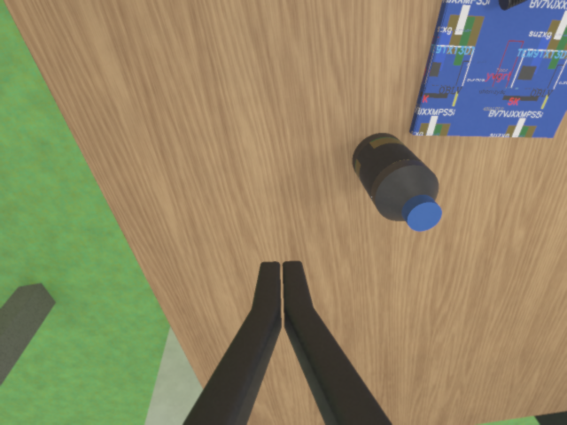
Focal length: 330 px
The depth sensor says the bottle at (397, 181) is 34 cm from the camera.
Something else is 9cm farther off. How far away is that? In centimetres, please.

43cm

